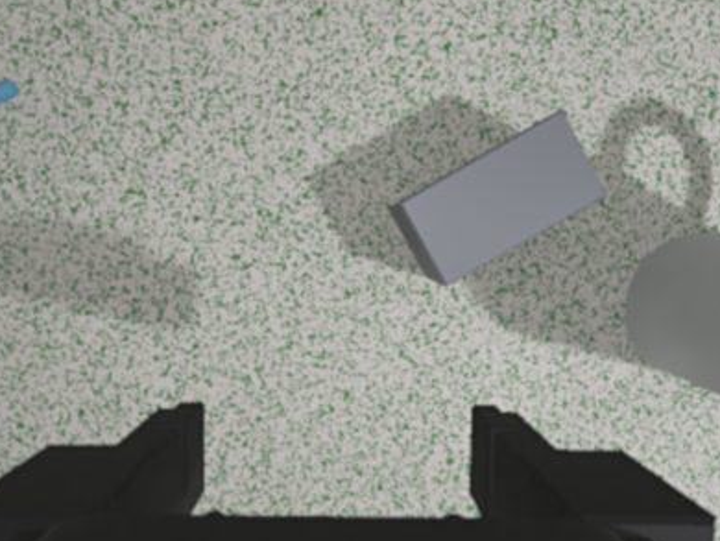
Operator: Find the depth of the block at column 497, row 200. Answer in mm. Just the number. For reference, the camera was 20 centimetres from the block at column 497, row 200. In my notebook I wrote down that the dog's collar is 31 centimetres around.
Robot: 200
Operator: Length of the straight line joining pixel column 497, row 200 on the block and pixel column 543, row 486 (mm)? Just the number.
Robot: 129
